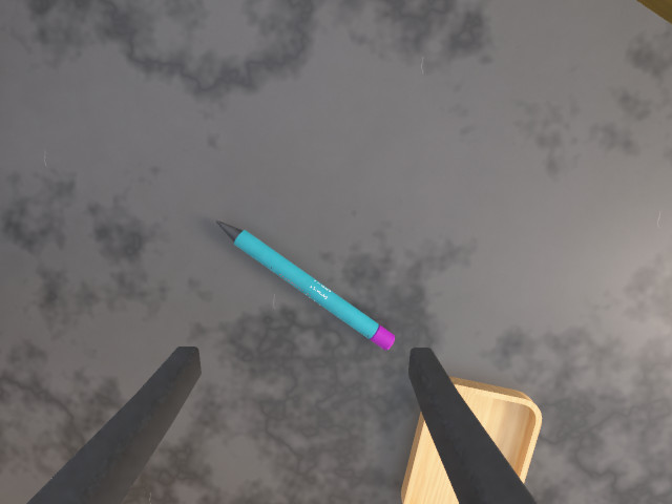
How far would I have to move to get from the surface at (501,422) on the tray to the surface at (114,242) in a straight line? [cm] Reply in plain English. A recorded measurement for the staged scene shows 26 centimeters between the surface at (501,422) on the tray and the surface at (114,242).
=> Taking depth into account, the surface at (501,422) on the tray and the surface at (114,242) are 26 cm apart.
